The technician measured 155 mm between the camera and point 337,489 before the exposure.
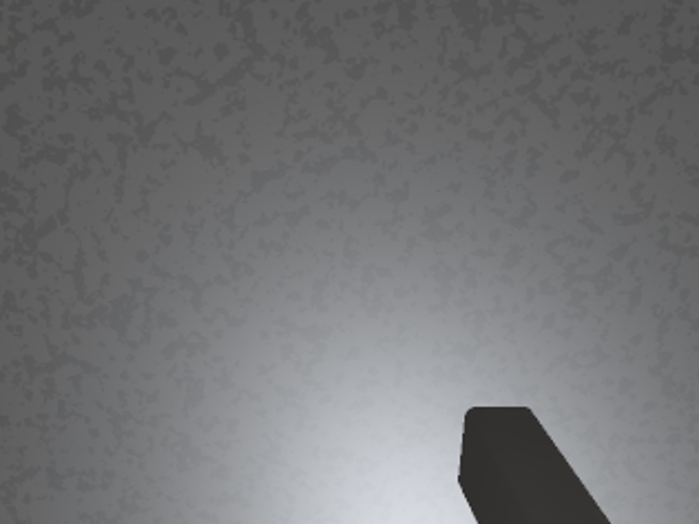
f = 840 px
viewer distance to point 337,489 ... 155 mm
